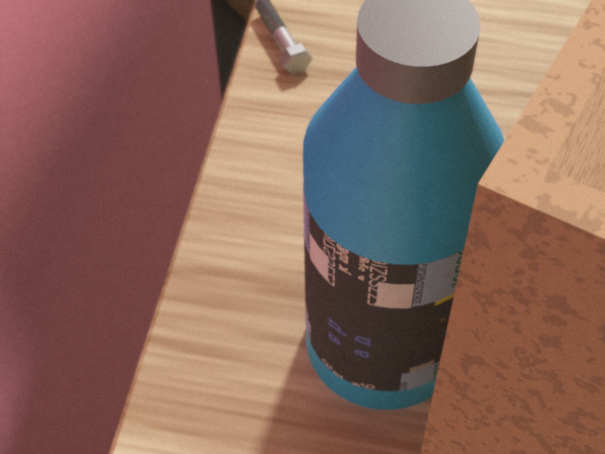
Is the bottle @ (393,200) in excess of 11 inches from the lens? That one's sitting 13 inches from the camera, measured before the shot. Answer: yep
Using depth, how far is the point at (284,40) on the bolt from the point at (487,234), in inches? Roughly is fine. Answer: Straight line: 16 inches.
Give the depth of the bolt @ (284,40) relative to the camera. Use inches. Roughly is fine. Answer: 22 inches.
